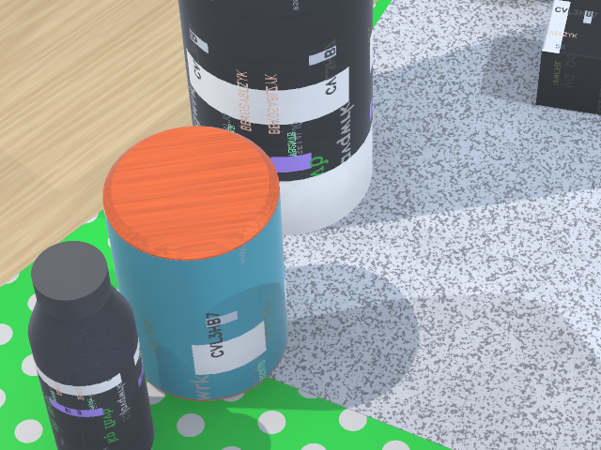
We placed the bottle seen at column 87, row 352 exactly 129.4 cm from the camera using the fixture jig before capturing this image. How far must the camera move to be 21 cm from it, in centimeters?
108.4 cm
